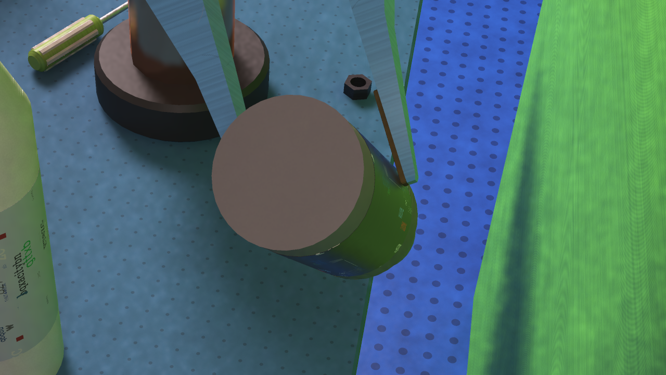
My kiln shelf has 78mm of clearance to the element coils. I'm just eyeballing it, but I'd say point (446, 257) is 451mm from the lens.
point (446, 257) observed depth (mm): 1699
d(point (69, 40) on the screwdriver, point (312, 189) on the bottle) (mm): 622
